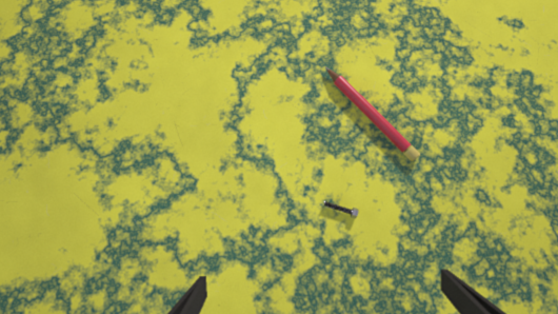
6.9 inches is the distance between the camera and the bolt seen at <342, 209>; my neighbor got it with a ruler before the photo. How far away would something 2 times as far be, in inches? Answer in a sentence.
It works out to 13.8 inches.
